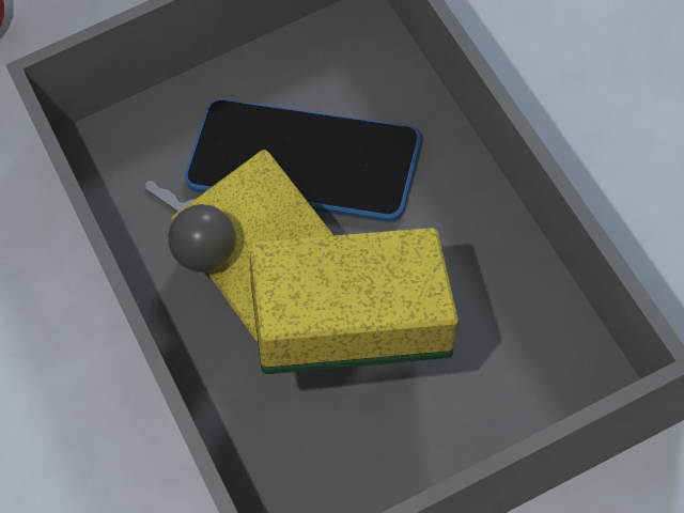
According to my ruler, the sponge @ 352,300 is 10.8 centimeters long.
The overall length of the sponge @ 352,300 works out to 10.8 centimeters.
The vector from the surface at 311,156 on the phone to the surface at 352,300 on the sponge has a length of 17.2 centimeters.
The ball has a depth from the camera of 83.8 centimeters.
